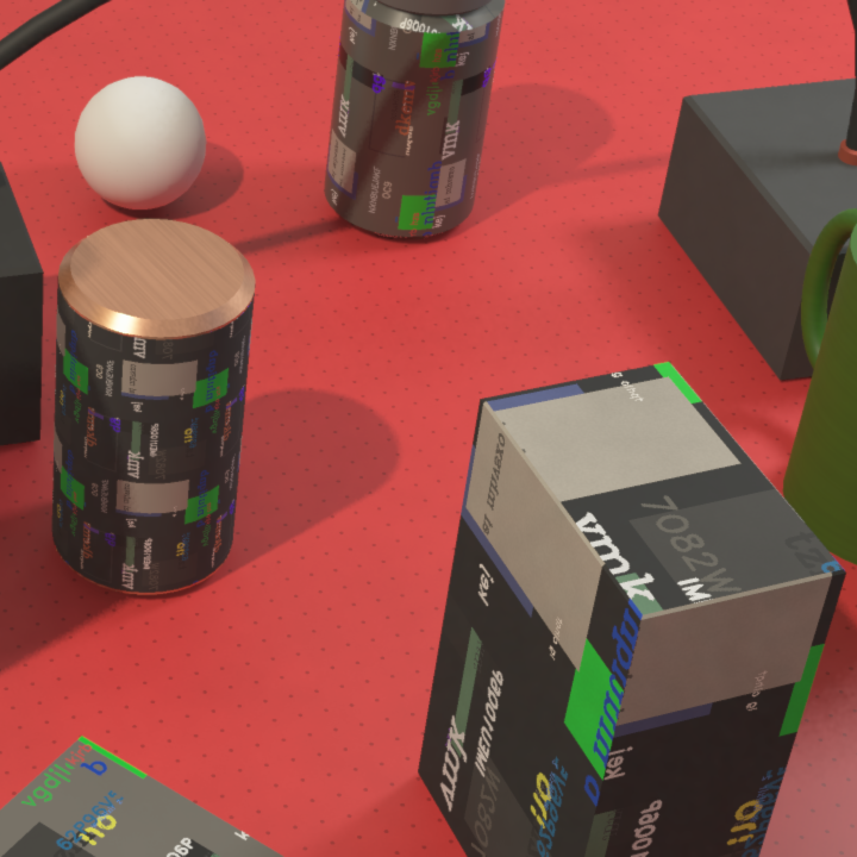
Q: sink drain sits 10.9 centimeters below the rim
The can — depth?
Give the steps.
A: Physical span: about 13.3 cm
Edges: (148, 594), (157, 220)
Span in the image = sqrt((157 - 148)^2 + (594 - 220)^2) = 374 px
Focal length: about 2390 px
Depth = focal length * physical span / span in the image = 2390 * 13.3 / 374 = 85.0 cm
